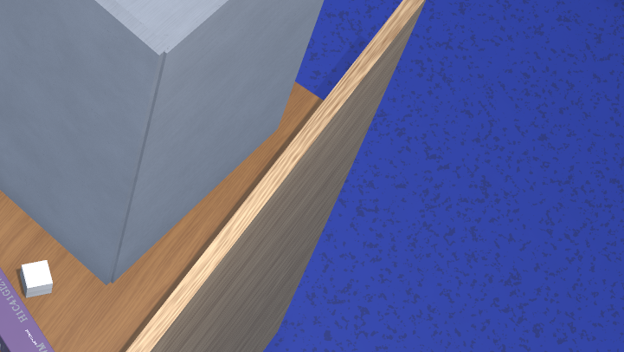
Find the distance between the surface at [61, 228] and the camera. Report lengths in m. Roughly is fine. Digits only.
2.2
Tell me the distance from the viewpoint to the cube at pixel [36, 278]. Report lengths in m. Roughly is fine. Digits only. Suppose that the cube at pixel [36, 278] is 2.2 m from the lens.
2.2
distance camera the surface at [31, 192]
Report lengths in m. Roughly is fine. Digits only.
2.2
